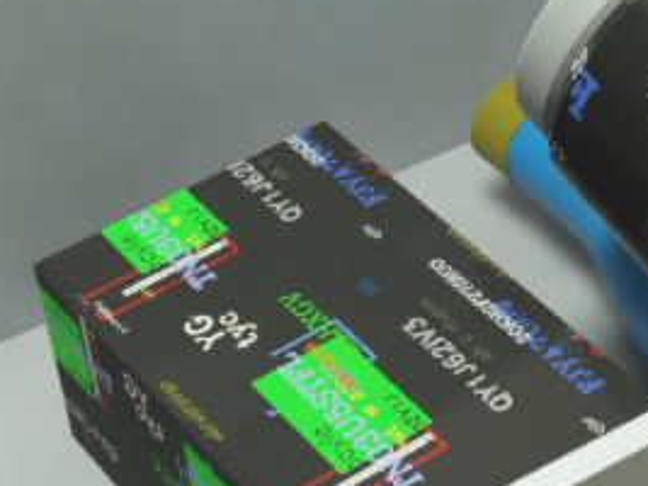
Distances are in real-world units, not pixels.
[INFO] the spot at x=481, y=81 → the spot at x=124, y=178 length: 0.14 metres
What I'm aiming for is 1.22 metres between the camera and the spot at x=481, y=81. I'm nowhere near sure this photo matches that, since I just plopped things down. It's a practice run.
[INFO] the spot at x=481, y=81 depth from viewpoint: 0.68 metres
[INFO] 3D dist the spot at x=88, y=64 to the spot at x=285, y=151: 0.06 metres
